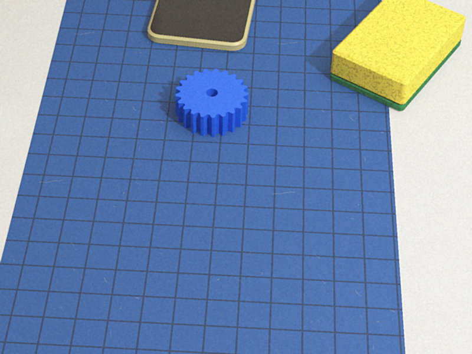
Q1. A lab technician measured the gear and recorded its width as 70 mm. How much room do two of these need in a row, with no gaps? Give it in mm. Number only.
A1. 140

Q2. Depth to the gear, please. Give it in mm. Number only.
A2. 1075

